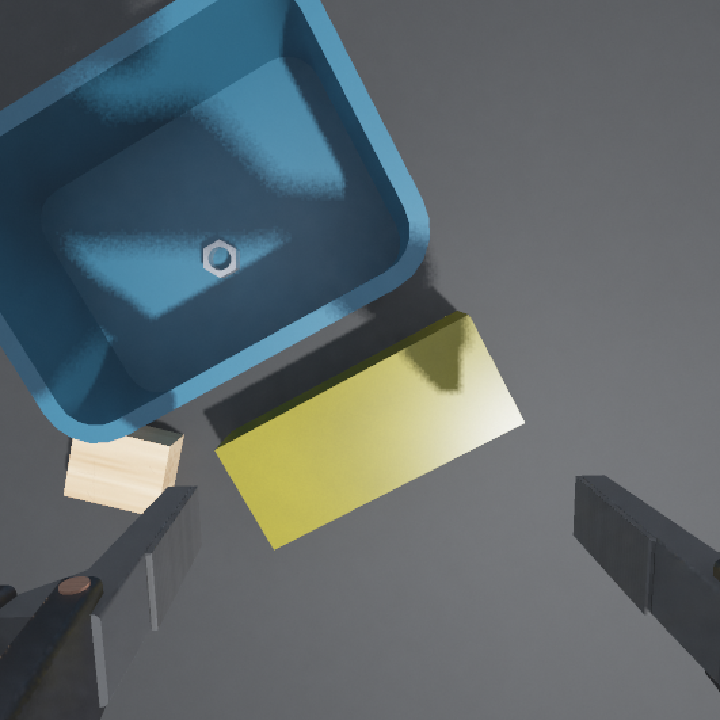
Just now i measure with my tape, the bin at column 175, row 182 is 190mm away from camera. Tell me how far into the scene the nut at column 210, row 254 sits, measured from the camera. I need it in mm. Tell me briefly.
Depth: 189mm.

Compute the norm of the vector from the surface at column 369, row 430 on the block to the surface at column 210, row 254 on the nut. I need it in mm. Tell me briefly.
It comes to 80mm.

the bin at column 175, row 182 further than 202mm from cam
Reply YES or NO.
NO

